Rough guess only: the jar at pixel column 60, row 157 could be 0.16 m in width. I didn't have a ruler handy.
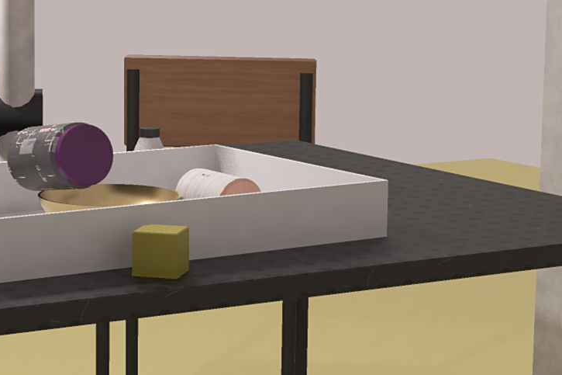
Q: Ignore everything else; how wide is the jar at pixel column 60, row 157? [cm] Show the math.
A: Depth ≈ 246.3 cm
Opposite edges: (57, 124), (63, 189)
Apparent size = √((63 − 57)² + (189 − 124)²) = 65 px
Focal length ≈ 1930 px
True size = depth × apparent size ÷ focal length = 246.3 × 65 ÷ 1930 = 8.3 cm
